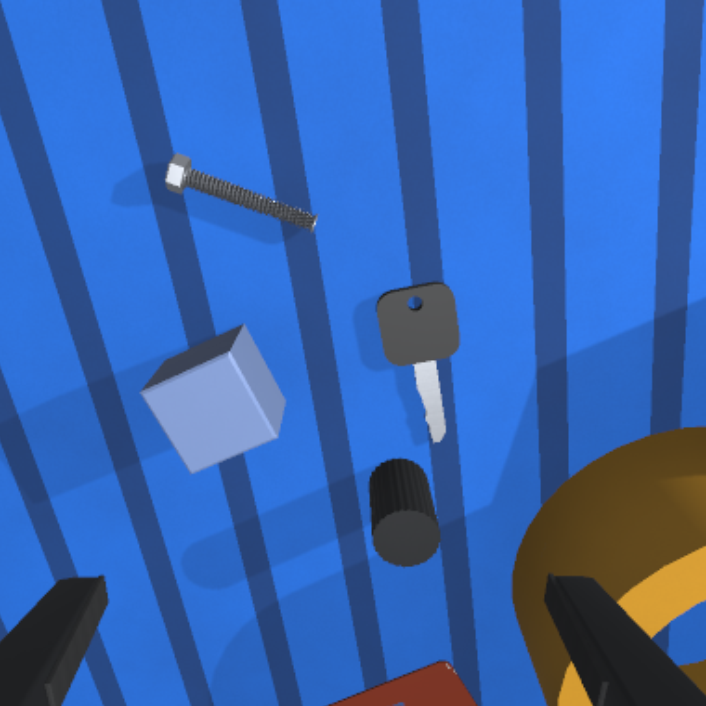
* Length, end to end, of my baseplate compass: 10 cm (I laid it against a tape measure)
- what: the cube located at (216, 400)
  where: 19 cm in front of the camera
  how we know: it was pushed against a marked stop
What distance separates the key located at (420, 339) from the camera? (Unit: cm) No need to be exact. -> It's 21 cm away.
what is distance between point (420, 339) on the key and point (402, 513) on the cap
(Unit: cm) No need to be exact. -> It comes to 6 cm.
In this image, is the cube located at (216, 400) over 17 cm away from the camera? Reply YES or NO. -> YES
